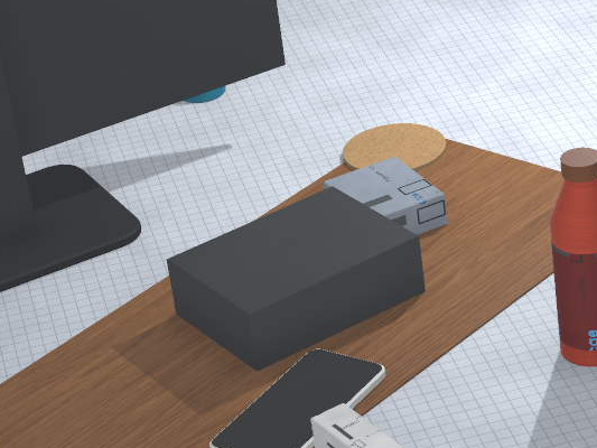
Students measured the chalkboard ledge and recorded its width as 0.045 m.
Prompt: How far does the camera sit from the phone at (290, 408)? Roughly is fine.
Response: Maybe 1.8 m.

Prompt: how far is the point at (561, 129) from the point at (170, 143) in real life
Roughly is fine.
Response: roughly 0.4 m

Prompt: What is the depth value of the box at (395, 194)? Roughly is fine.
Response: Looks like 2 m.

